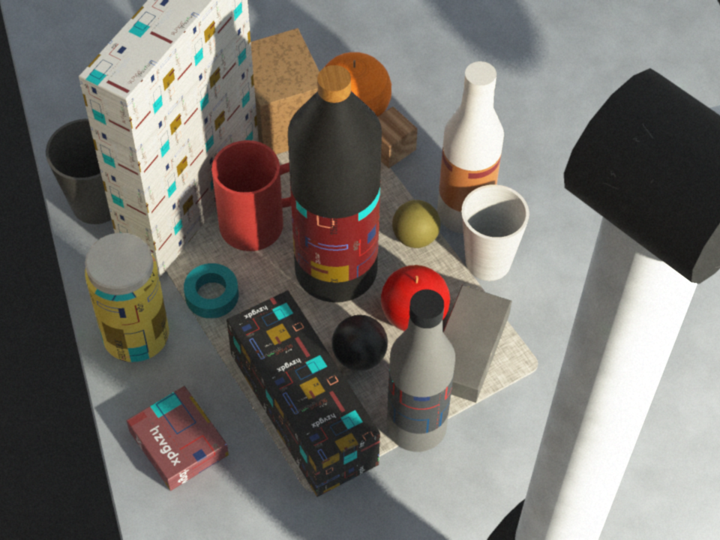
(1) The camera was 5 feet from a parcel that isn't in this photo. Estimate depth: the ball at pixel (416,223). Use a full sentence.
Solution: The camera depth at the ball at pixel (416,223) is 5.2 feet.
